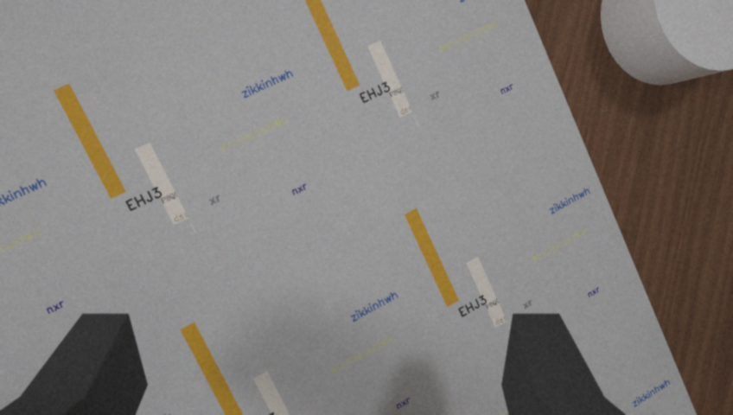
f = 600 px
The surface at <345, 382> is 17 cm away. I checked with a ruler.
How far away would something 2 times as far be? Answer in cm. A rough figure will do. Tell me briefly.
That would be 34 cm.

